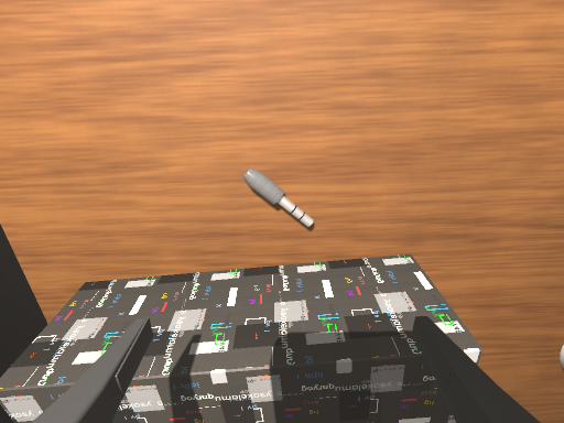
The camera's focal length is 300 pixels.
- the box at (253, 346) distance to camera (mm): 162
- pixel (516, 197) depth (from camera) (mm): 210
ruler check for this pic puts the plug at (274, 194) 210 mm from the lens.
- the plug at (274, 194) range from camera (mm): 210
